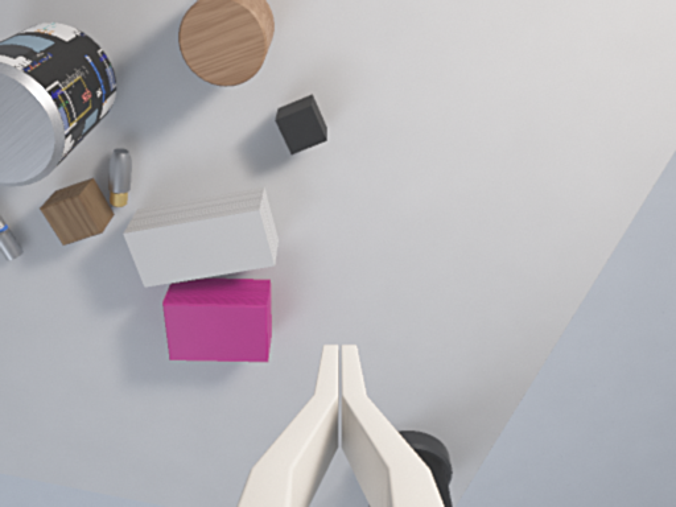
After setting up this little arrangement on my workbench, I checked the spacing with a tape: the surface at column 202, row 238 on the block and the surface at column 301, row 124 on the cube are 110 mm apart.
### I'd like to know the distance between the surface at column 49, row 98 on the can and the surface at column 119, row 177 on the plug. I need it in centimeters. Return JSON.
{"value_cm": 12.3}

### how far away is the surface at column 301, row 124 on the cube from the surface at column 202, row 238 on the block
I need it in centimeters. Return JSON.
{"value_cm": 11}

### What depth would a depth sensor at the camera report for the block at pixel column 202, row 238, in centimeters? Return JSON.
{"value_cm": 46.7}

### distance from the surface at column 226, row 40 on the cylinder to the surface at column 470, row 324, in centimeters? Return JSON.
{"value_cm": 31.4}

